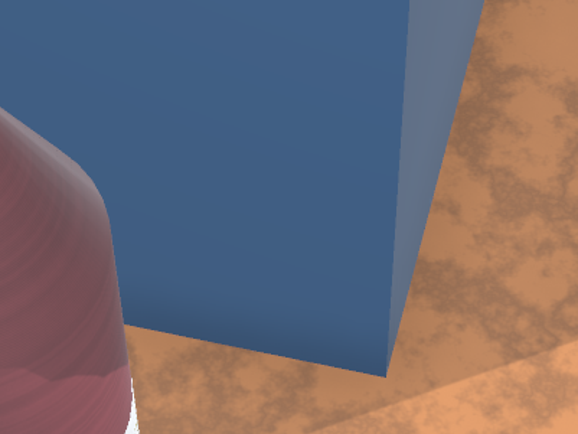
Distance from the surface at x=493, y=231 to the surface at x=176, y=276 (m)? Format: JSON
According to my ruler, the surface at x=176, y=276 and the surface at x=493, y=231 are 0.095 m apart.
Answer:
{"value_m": 0.095}
